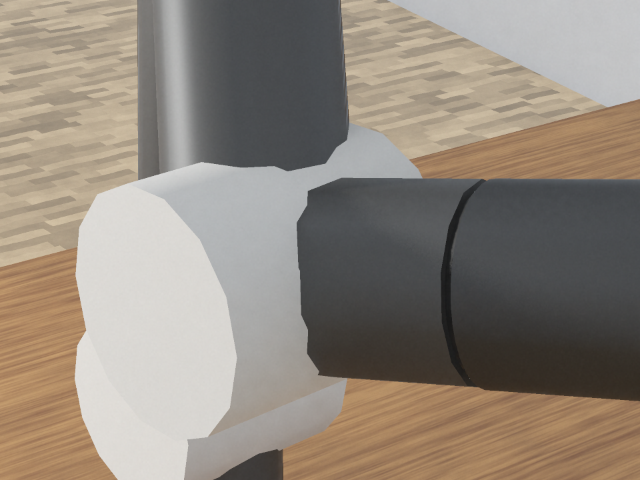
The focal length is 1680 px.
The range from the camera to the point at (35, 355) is 1.013m.
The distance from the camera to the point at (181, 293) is 0.453m.
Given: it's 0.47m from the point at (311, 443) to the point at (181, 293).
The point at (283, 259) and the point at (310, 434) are 0.247m apart.
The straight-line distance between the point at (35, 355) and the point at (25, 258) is 1.927m.
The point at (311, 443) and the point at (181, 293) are 0.47m apart.
